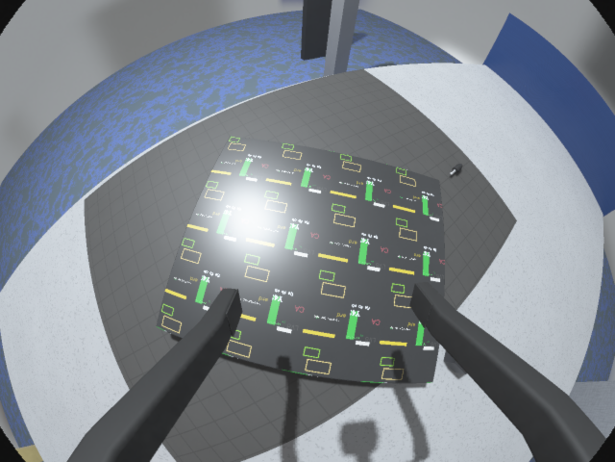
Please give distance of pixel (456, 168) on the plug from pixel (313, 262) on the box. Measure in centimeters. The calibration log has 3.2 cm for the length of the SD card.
24.1 cm

